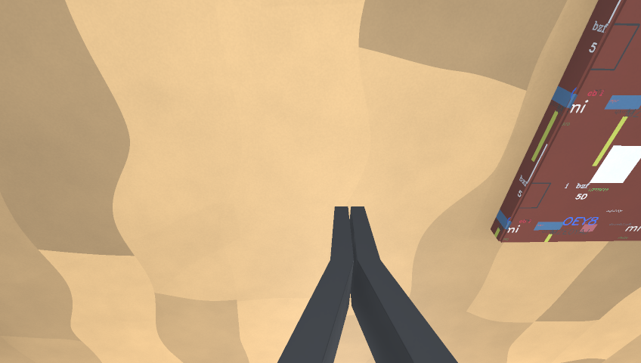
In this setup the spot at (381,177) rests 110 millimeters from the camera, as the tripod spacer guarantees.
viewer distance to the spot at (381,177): 110 millimeters
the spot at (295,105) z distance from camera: 93 millimeters
